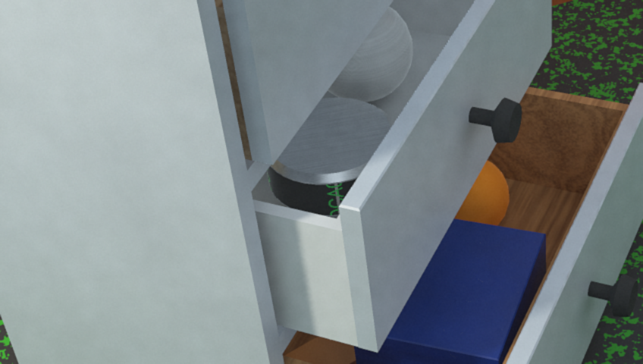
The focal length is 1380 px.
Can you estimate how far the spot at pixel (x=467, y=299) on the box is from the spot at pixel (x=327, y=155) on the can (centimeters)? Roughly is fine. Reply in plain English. roughly 12cm
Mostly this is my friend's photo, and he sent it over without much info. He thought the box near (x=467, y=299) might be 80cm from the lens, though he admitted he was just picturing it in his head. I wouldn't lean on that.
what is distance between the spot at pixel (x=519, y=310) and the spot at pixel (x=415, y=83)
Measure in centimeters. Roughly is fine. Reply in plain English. I get 20cm.
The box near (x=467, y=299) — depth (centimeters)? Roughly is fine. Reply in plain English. Depth: 84cm.
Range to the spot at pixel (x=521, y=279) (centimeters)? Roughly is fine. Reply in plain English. It's roughly 85cm from the lens.
